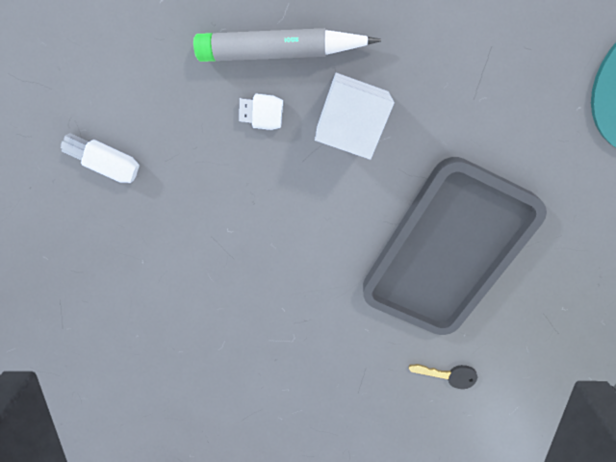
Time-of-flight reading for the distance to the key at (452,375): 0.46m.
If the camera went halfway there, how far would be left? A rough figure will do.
0.23m.
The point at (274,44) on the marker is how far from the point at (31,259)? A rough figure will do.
0.31m.
